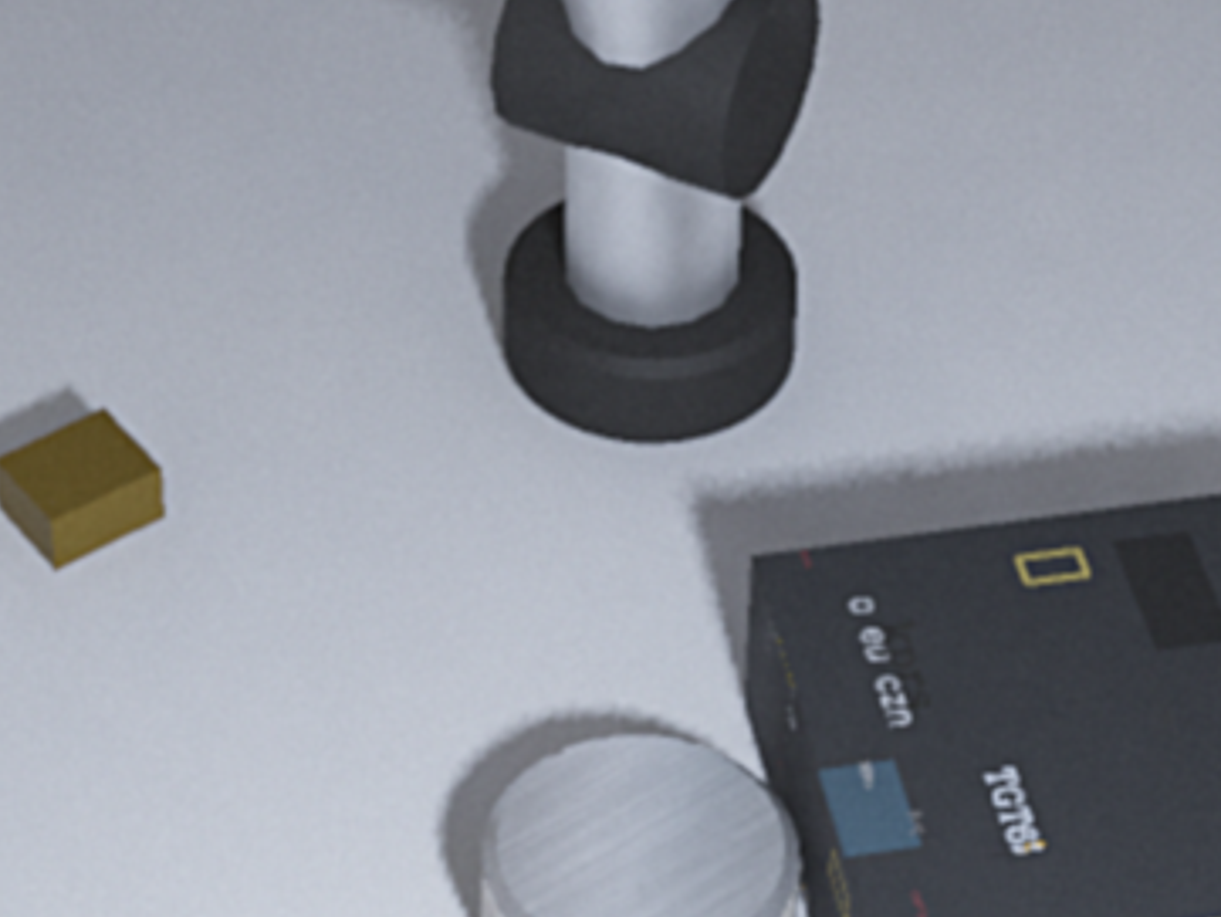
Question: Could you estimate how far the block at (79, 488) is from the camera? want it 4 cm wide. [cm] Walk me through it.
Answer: Physical size: about 4.3 cm
Endpoints: (12, 520), (147, 457)
Size in pixels = sqrt((147 - 12)^2 + (520 - 457)^2) = 149 px
Focal length: about 4610 px
Distance from the camera = focal length * physical size / size in pixels = 4610 * 4.3 / 149 = 133.0 cm
